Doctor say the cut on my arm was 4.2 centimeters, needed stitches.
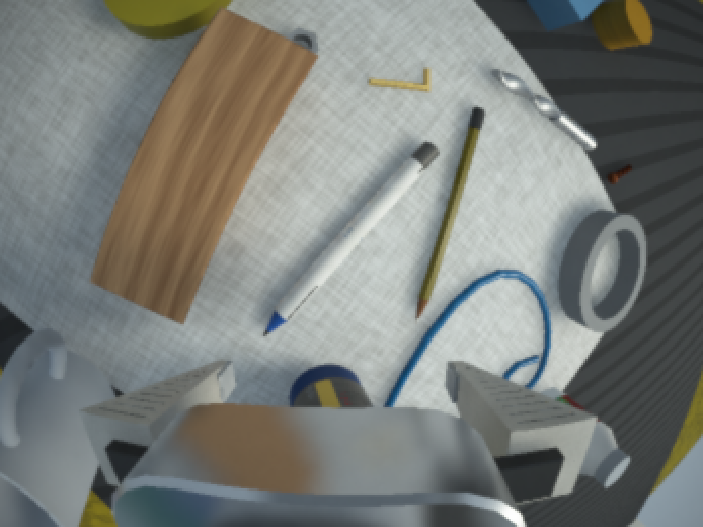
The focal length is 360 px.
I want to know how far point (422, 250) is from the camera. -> around 20.4 centimeters
